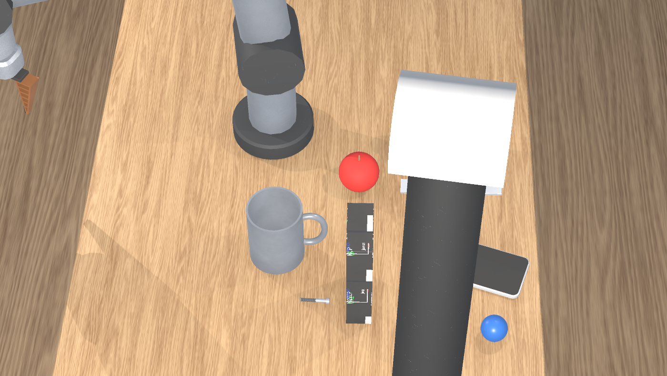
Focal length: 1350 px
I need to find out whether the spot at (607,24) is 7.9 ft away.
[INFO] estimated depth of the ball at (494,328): 6.4 ft.
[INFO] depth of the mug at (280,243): 6.6 ft.
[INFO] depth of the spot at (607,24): 10.7 ft.
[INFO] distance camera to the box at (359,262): 6.2 ft.
